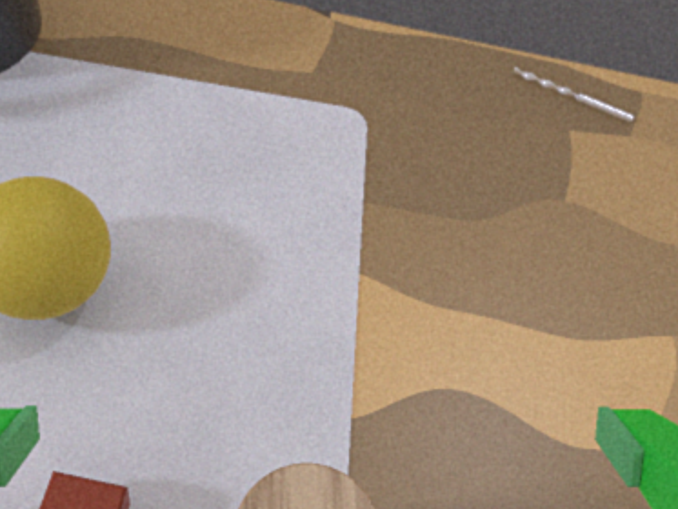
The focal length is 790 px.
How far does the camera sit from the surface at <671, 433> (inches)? 5.4 inches.
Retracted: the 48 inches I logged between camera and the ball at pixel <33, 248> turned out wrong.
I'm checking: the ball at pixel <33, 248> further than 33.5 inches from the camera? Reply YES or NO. NO.
